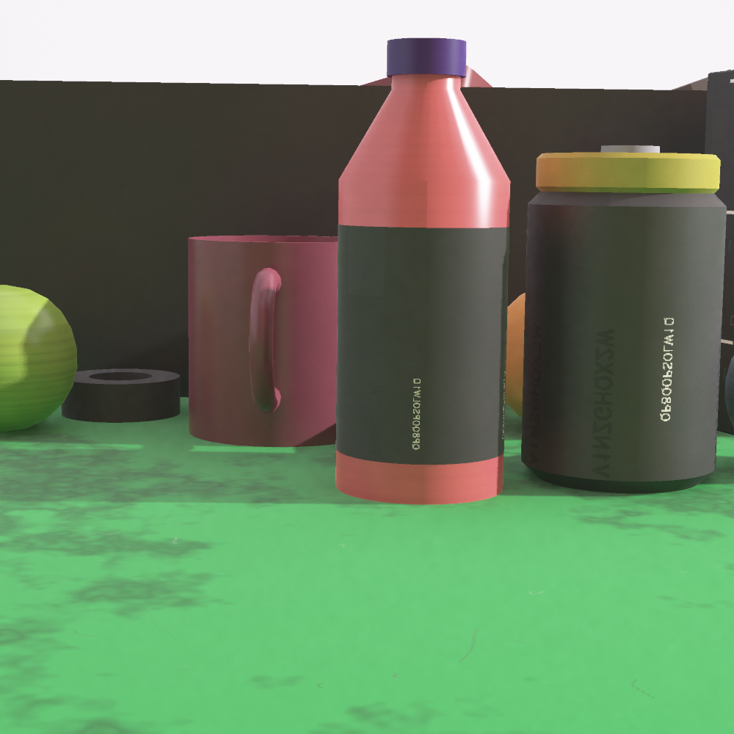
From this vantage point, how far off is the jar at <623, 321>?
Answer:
0.545m
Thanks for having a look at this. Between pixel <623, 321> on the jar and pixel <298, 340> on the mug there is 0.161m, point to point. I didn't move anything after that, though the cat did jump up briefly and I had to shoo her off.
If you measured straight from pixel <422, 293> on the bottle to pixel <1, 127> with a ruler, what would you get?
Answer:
0.345m
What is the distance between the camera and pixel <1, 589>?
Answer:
0.418m
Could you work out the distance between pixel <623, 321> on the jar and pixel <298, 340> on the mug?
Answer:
0.161m
